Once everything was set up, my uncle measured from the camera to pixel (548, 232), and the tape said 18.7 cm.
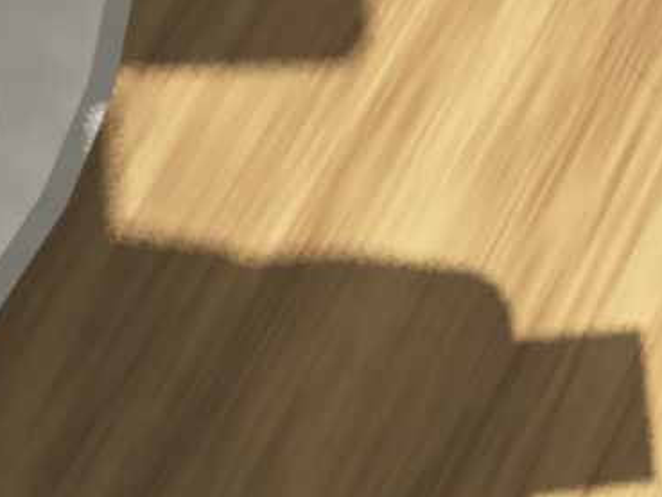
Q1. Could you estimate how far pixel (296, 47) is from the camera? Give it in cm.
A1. 18.8 cm

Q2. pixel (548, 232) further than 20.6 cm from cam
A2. no

